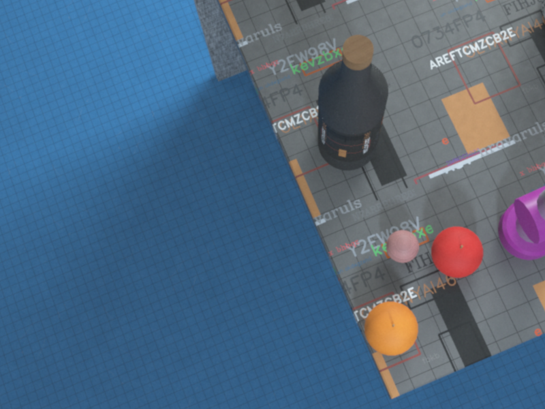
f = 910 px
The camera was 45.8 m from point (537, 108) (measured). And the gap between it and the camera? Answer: It looks closer to 45.8 inches, so I'd double-check that 45.8 m.
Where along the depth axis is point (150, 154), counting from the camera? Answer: 75.9 inches
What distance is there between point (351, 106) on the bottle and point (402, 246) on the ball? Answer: 8.6 inches
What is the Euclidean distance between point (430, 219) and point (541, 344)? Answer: 31.1 inches
